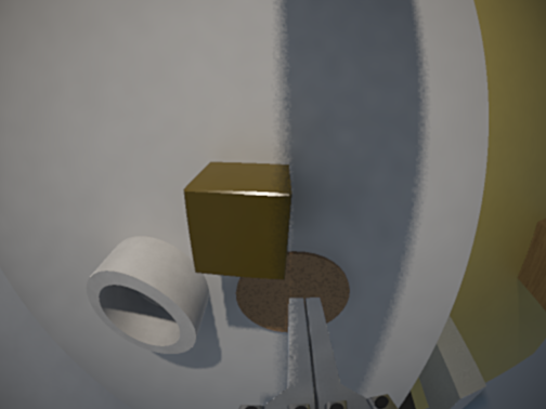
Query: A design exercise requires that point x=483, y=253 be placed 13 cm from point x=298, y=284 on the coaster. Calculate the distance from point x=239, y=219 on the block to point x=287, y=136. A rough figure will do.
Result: About 7 cm.
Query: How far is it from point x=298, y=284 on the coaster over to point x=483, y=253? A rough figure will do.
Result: roughly 175 cm
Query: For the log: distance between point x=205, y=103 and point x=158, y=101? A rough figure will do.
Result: That's roughly 3 cm.
